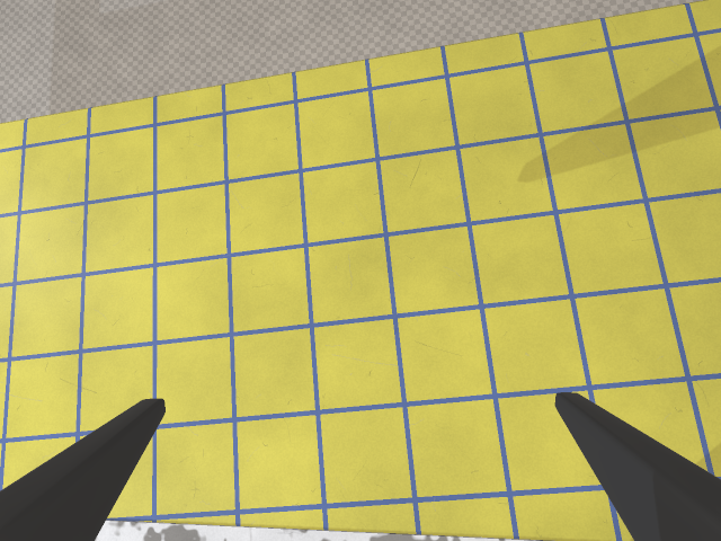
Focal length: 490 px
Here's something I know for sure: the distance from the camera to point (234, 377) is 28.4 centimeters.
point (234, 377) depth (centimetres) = 28.4
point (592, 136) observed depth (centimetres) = 28.4
